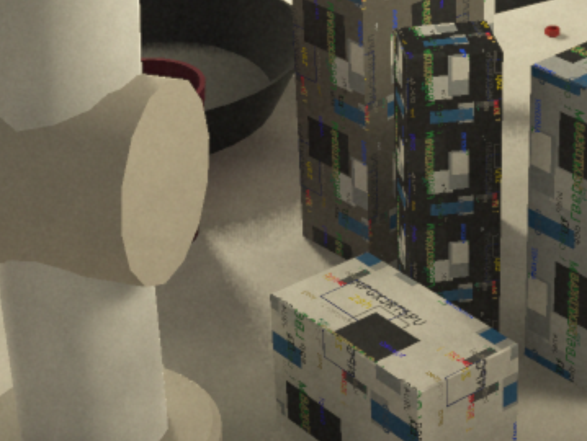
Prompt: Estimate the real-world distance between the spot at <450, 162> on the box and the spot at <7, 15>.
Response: about 25.4 centimeters

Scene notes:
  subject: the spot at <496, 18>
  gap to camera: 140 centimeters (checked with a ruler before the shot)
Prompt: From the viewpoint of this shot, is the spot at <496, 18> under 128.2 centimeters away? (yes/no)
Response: no

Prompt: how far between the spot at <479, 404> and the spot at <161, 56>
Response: about 52.8 centimeters

